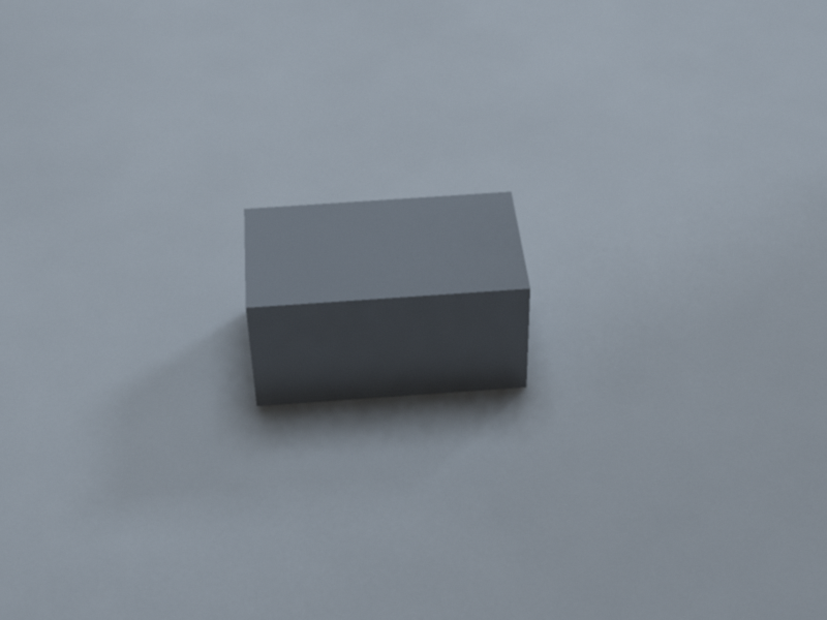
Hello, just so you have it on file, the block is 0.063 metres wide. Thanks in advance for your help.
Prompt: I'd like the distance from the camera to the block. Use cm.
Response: About 38.5cm

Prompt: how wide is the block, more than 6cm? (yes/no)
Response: Yes

